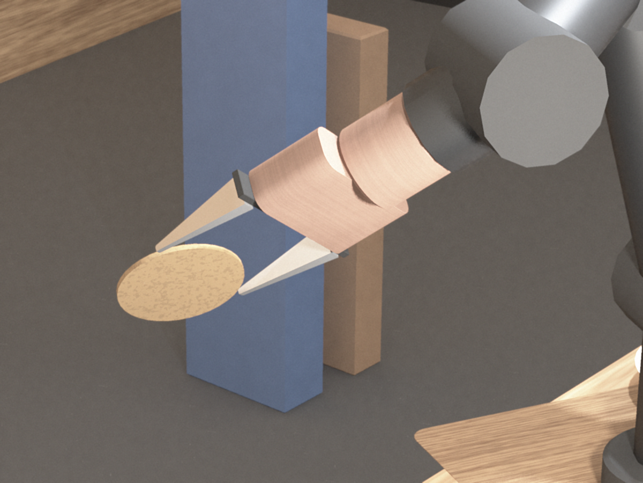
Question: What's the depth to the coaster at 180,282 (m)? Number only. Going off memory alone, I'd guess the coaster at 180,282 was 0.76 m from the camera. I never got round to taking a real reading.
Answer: 1.58

